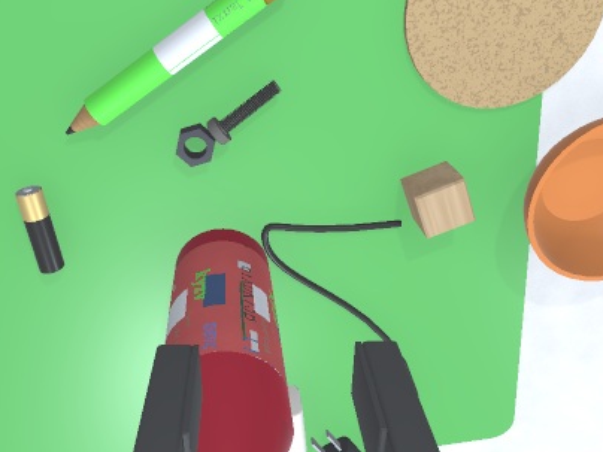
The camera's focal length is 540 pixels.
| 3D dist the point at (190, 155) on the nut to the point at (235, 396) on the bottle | 0.134 m |
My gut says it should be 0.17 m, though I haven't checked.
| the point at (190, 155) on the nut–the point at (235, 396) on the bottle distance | 0.134 m |
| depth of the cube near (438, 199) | 0.297 m |
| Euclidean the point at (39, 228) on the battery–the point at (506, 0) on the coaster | 0.271 m |
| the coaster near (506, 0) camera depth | 0.276 m |
